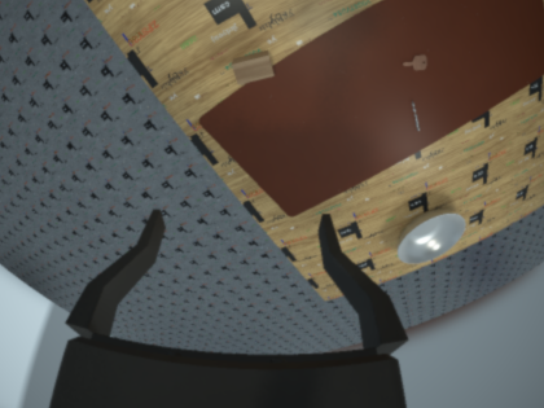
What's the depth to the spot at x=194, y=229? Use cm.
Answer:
201.2 centimetres
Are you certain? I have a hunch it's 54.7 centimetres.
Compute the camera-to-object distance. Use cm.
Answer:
201.2 centimetres
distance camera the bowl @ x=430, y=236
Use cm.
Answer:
65.1 centimetres
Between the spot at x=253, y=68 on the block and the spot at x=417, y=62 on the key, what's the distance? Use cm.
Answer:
25 centimetres
